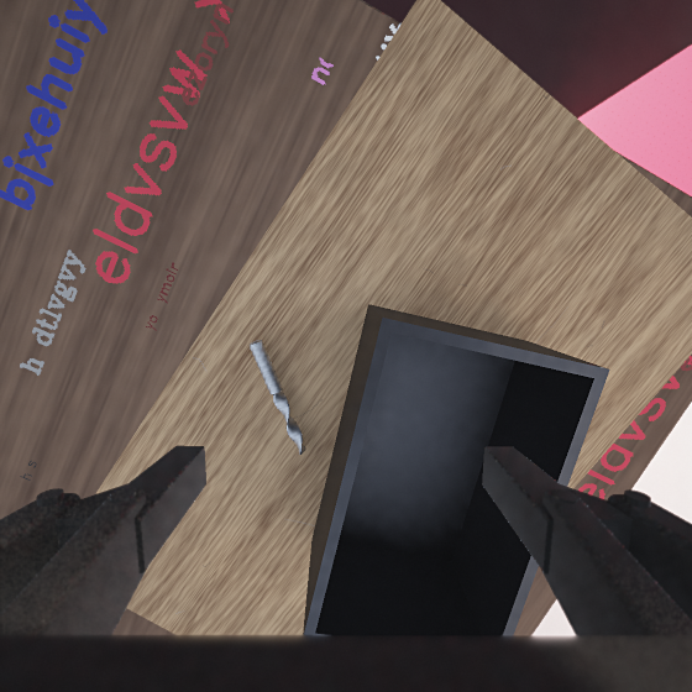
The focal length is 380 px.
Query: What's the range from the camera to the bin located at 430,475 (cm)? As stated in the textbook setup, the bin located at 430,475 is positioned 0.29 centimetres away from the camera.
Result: I think there's been a mix-up: it looks like 26 centimetres, not 0.29 centimetres.
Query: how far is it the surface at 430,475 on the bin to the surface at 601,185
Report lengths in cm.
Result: 21 centimetres
